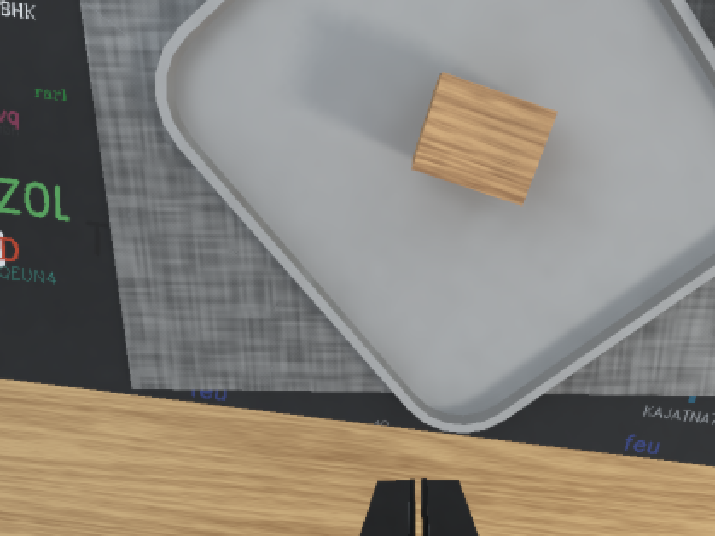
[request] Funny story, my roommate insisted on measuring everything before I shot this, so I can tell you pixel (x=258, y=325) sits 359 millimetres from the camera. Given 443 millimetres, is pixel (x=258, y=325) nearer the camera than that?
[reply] Yes.
